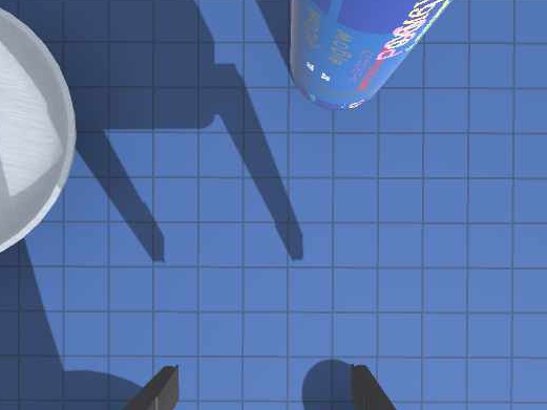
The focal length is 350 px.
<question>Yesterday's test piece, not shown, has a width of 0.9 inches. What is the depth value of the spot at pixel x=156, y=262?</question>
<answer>It's 7.8 inches away.</answer>
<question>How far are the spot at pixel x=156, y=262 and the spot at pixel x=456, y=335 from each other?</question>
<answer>Somewhere around 6.8 inches.</answer>
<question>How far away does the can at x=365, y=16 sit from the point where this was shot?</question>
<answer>I'd estimate 3.7 inches.</answer>
